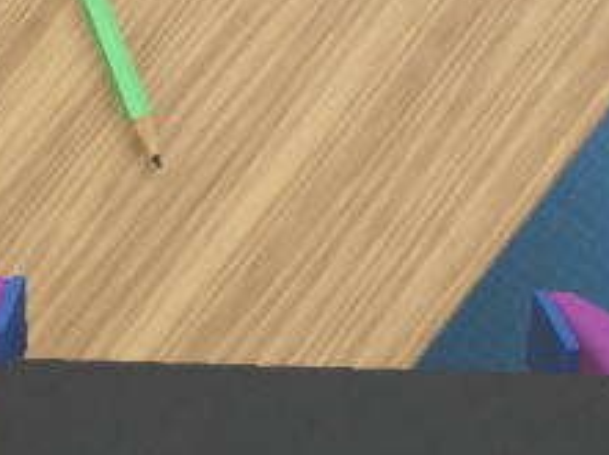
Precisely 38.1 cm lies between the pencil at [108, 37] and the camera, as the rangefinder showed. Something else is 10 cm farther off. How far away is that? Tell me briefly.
That comes to 48.1 cm.
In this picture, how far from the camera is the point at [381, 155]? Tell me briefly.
38.3 cm from the camera.
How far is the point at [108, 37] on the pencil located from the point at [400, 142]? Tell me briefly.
It comes to 10.6 cm.
